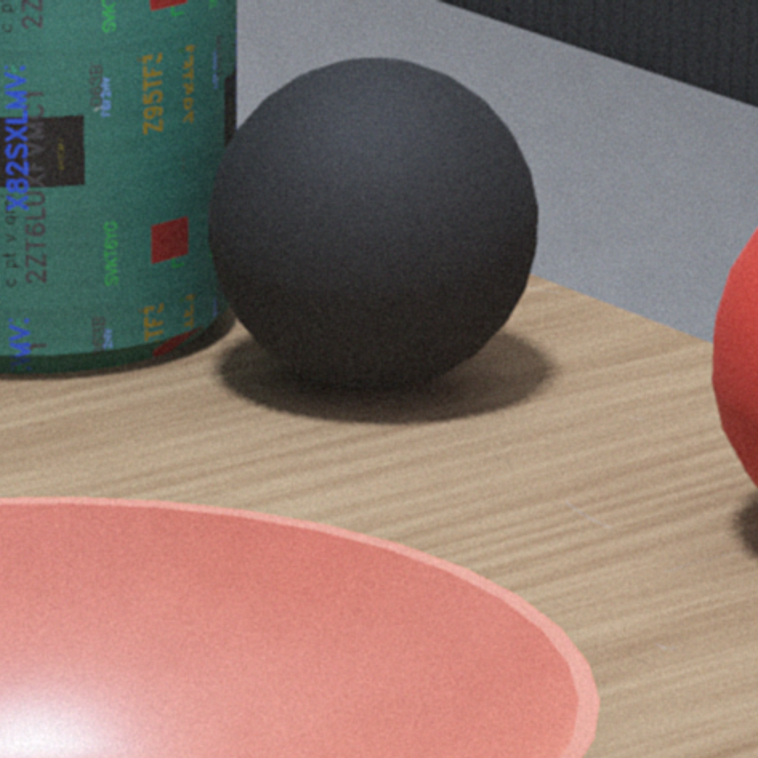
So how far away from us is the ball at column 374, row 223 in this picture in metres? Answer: approx. 0.925 meters
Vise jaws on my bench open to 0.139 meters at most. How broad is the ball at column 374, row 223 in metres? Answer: approx. 0.065 meters
